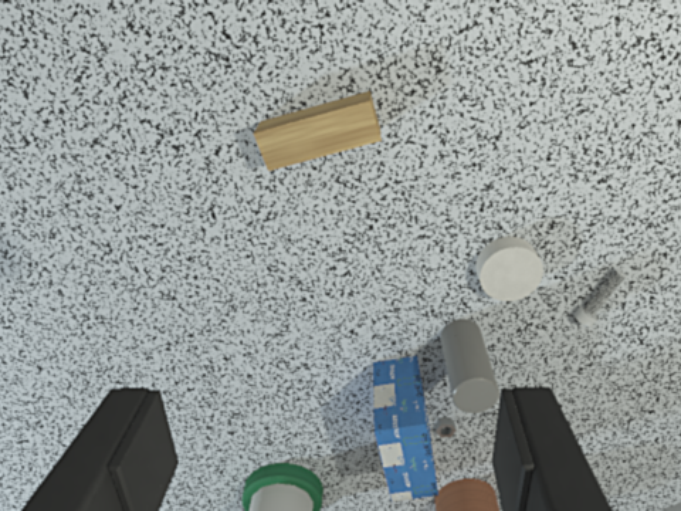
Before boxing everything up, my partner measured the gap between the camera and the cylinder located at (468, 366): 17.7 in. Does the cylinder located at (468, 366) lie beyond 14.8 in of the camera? Yes.
